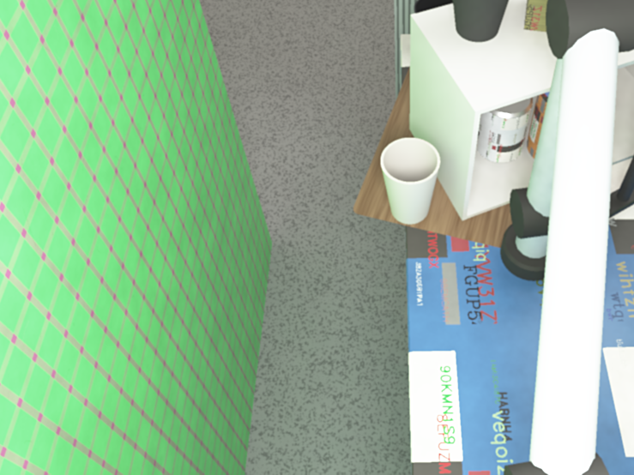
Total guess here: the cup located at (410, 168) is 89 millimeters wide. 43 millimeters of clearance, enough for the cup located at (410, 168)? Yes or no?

No

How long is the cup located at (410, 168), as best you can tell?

123 millimeters

